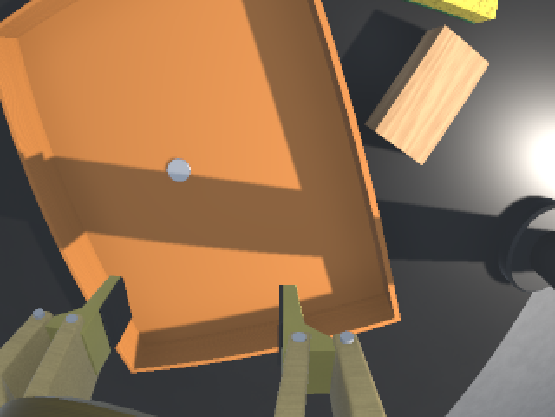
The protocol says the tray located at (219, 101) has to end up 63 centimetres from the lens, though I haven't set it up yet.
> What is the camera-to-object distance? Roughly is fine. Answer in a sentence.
I'd estimate 26 centimetres.
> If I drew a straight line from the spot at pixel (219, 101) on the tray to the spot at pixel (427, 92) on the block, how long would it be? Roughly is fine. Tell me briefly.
Close to 15 centimetres.
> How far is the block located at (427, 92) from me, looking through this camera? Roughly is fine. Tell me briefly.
About 22 centimetres.
